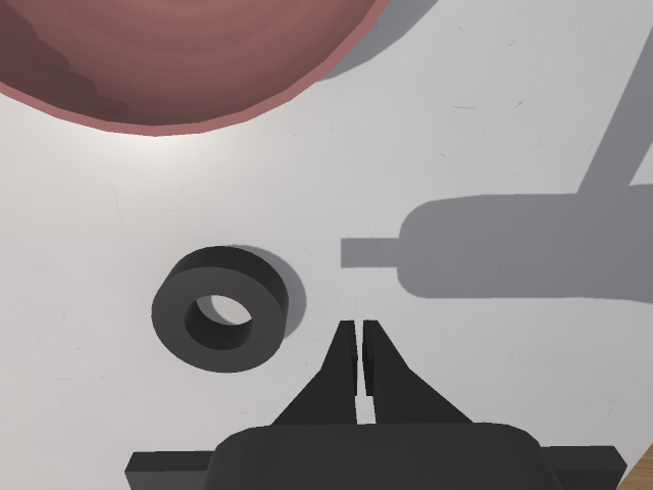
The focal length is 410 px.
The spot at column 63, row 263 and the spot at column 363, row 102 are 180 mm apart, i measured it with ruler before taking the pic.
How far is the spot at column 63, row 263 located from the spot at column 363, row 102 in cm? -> 18
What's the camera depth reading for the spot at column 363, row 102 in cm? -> 18.3
